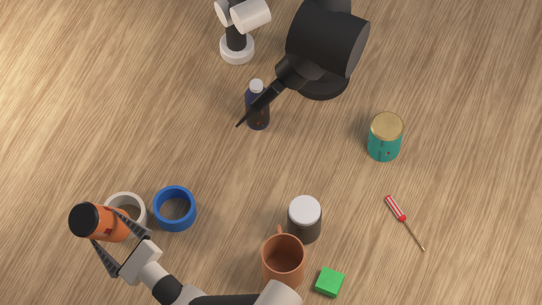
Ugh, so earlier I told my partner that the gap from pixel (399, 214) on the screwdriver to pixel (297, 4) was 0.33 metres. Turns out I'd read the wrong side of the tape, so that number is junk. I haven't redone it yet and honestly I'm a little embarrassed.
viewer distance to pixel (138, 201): 2.19 metres
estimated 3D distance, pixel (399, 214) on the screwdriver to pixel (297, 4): 0.62 metres
